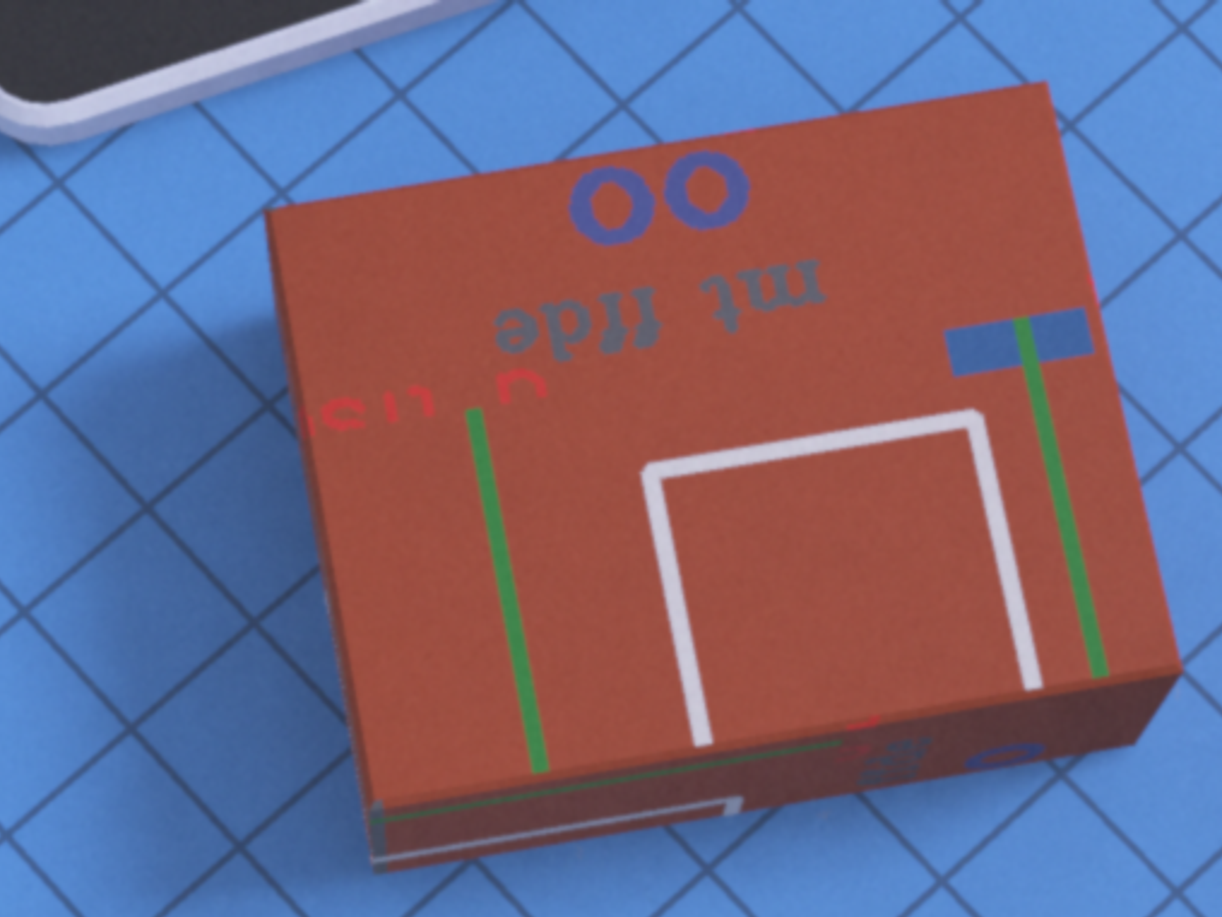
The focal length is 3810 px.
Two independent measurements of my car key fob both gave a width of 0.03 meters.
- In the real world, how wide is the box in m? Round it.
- Just about 0.09 meters.
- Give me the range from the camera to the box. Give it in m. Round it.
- That's 0.4 meters.
